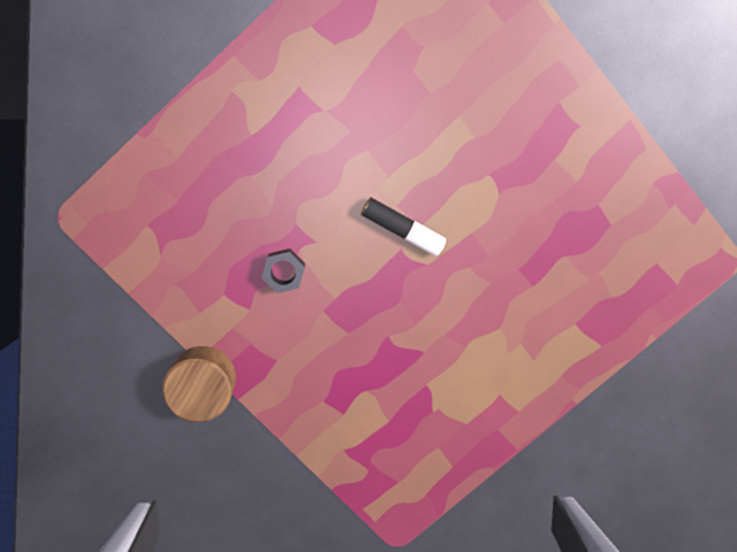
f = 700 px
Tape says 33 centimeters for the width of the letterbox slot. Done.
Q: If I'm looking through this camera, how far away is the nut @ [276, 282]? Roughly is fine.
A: Close to 35 centimeters.
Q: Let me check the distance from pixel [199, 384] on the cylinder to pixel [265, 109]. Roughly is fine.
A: The distance is about 14 centimeters.
